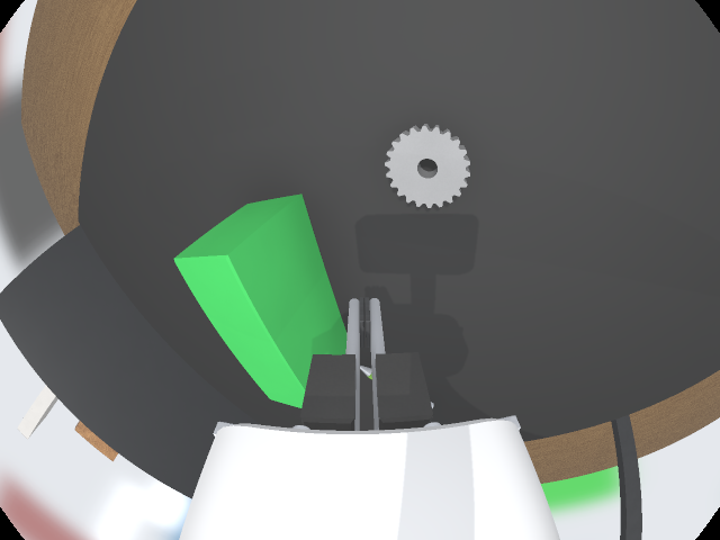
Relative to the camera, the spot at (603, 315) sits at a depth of 14 centimetres.
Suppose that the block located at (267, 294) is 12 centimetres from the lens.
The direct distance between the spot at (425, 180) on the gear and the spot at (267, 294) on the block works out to 9 centimetres.
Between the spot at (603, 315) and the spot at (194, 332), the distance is 45 centimetres.
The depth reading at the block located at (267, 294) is 12 centimetres.
